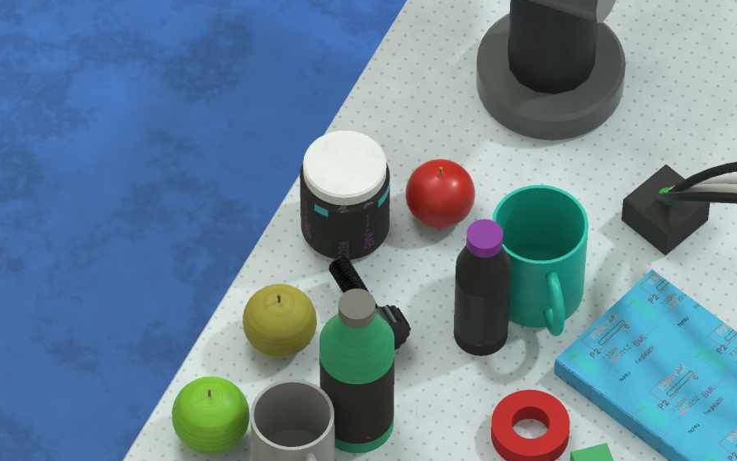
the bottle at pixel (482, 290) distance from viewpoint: 3.5 meters
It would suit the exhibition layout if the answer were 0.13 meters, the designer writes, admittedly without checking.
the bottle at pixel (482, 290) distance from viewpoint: 3.5 meters
